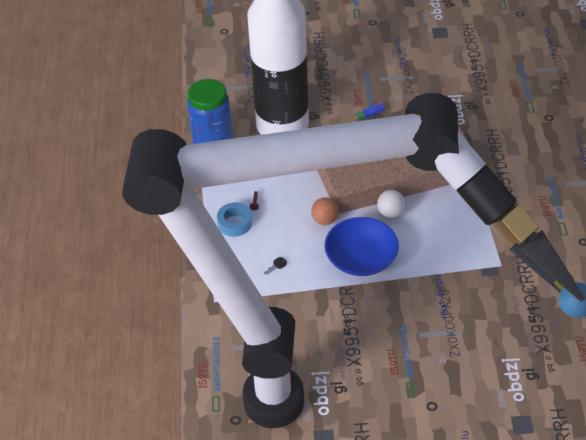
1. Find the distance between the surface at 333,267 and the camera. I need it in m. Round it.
1.8 m
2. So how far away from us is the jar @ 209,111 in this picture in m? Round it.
1.8 m
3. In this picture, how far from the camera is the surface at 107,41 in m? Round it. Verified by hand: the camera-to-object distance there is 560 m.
I think there's been a mix-up: it looks like 3.5 m, not 560 m.
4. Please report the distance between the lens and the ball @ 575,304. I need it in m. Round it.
1.4 m
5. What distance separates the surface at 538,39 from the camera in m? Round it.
2.1 m
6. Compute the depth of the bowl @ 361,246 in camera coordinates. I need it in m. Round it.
1.8 m
